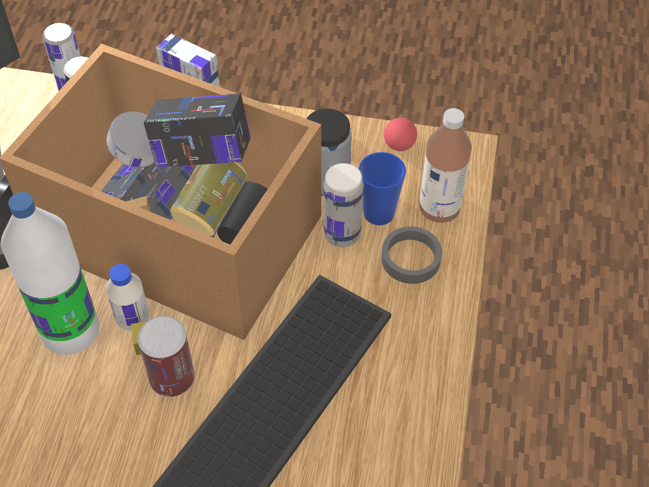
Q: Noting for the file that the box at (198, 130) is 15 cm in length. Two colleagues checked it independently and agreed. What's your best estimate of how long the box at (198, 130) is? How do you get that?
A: Actual size ~ 15.0 cm, as given
There's nothing to calculate: the length is 15.0 cm.
